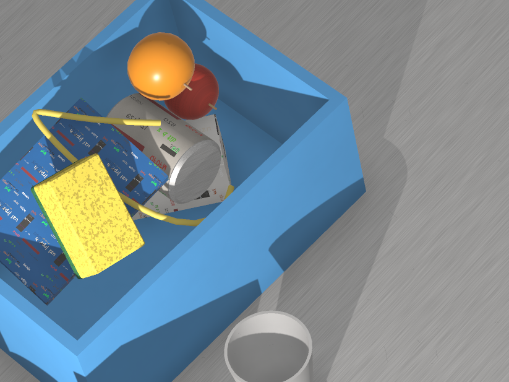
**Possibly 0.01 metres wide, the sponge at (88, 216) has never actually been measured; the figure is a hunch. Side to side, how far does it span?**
0.07 metres

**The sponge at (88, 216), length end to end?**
0.11 metres

